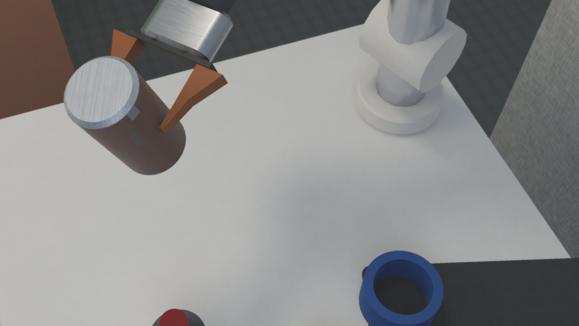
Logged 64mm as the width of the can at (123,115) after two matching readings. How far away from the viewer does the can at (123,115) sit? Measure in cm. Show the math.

Actual size = 6.4 cm (your figure)
Endpoints: (102, 145), (150, 87)
Apparent size = sqrt((150 - 102)**2 + (145 - 87)**2) = 75 px
Focal length ~ 690 px
Distance = focal length * actual size / apparent size = 690 * 6.4 / 75 = 58.9 cm
